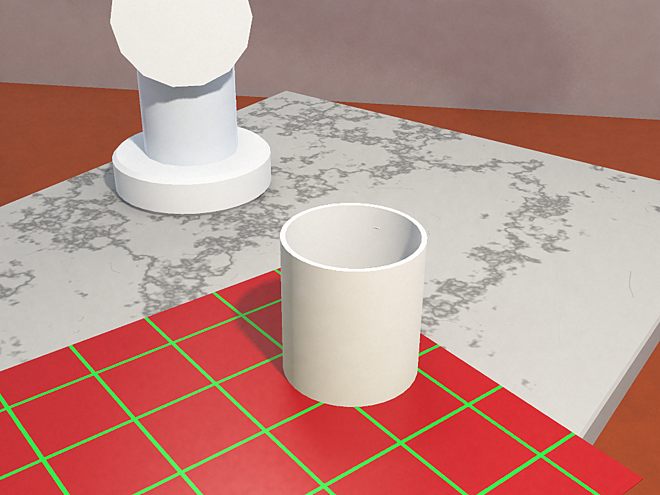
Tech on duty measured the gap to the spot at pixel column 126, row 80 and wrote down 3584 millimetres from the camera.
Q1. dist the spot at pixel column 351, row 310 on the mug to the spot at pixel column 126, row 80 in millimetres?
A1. It comes to 3364 millimetres.

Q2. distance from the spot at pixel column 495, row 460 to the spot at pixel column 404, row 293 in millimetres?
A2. I get 95 millimetres.

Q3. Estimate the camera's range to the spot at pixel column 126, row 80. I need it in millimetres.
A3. That's 3584 millimetres.

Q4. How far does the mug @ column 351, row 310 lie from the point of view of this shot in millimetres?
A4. Depth: 425 millimetres.

